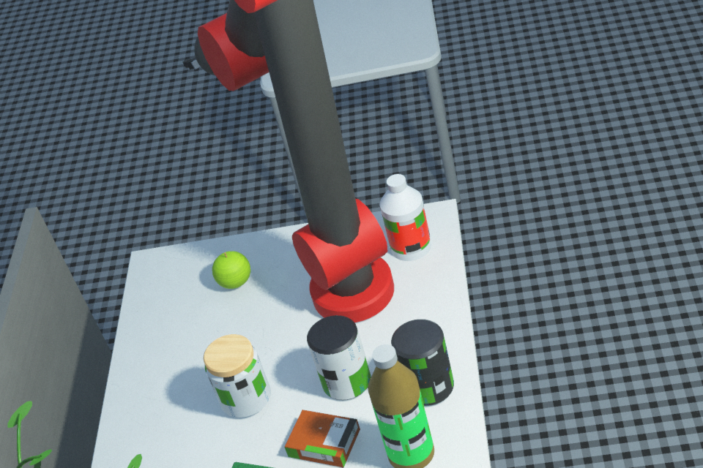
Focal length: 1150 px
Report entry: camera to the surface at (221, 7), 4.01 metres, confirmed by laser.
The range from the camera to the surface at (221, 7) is 4.01 metres.
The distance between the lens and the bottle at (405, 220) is 1.81 metres.
